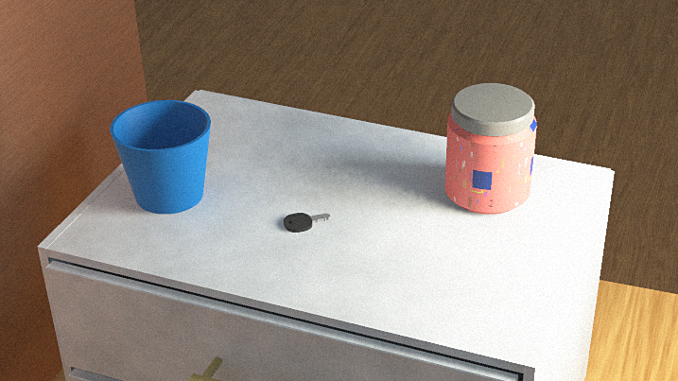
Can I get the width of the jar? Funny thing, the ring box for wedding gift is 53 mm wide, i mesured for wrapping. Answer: 78 mm
